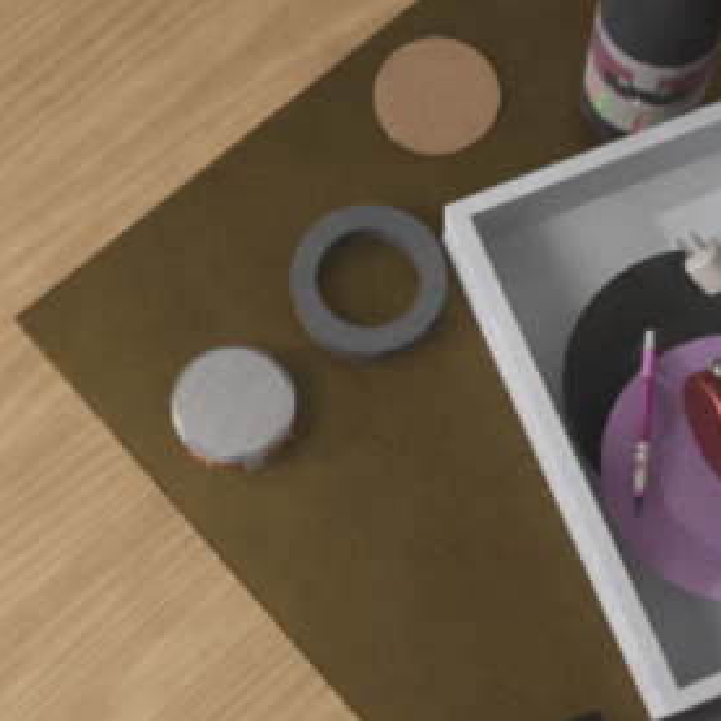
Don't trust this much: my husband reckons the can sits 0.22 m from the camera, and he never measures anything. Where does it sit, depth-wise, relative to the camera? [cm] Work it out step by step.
Physical size: about 8.5 cm
Edges: (173, 407), (295, 407)
Size in pixels = 295 - 173 = 122 px
Focal length: about 2000 px
Distance = focal length * physical size / size in pixels = 2000 * 8.5 / 122 = 139.3 cm
